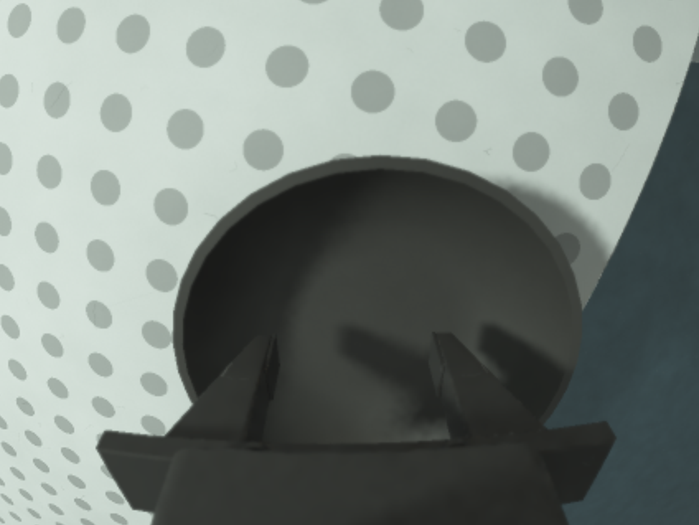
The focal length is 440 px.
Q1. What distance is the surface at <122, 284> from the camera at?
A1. 0.138 m

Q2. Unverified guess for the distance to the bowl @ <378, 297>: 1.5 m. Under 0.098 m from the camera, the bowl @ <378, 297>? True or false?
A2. False

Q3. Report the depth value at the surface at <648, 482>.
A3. 1.075 m

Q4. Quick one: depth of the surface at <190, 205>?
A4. 0.126 m

